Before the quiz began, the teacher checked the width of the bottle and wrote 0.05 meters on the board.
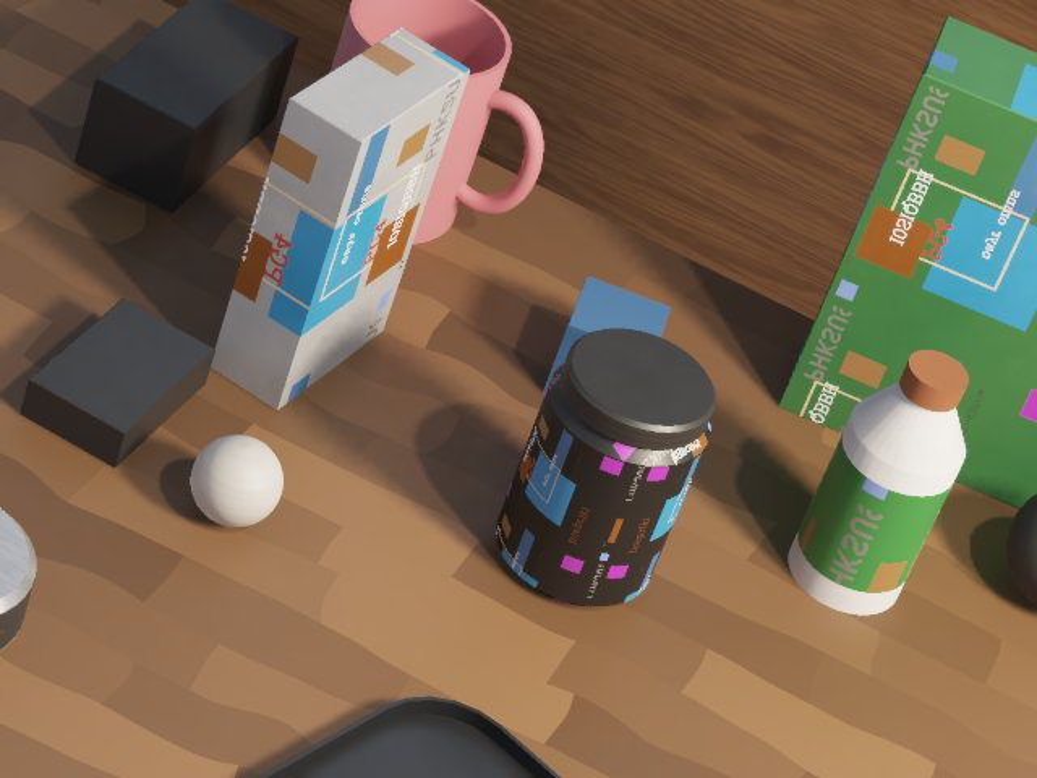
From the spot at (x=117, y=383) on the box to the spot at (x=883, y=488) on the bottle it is 0.32 meters.
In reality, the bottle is 0.05 meters wide.
